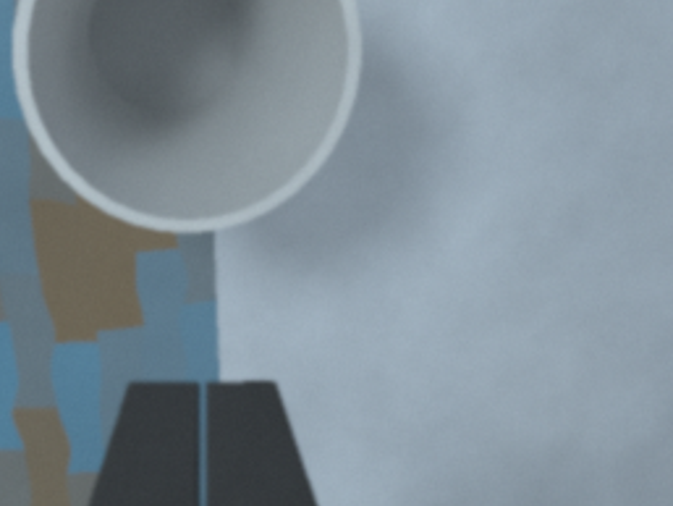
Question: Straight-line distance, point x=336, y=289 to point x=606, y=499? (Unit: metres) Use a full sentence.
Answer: The vector from point x=336, y=289 to point x=606, y=499 has a length of 0.166 m.

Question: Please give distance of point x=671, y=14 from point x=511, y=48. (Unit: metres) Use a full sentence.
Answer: Measured point to point, point x=671, y=14 and point x=511, y=48 are 0.058 m apart.

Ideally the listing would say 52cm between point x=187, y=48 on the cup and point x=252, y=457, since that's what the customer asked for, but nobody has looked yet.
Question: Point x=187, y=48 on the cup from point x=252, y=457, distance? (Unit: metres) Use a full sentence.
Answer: Point x=187, y=48 on the cup and point x=252, y=457 are 0.206 m apart.

